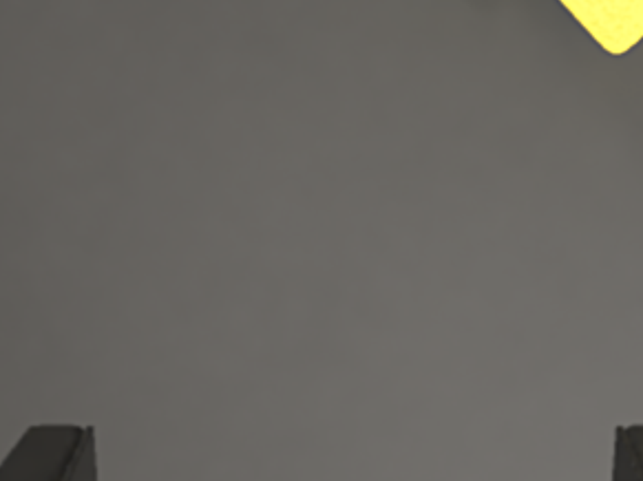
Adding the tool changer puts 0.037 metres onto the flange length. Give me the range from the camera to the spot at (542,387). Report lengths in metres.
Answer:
0.27 metres
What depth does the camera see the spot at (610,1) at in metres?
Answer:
0.2 metres
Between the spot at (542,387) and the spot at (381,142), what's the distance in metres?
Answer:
0.07 metres
